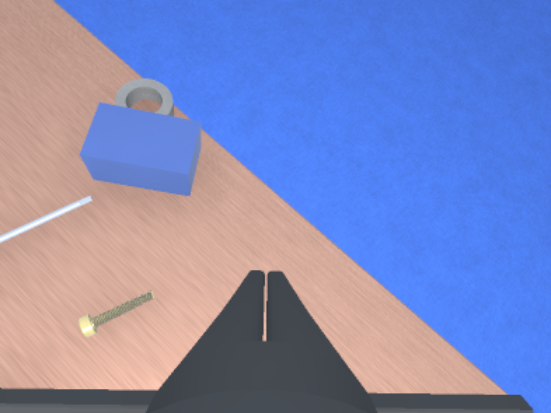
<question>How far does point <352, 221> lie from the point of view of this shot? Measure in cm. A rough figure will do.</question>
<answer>107 centimeters</answer>
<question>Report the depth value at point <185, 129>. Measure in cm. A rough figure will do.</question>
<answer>32 centimeters</answer>
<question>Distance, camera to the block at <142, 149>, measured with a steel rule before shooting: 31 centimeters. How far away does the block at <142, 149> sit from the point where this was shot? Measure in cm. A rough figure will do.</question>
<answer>31 centimeters</answer>
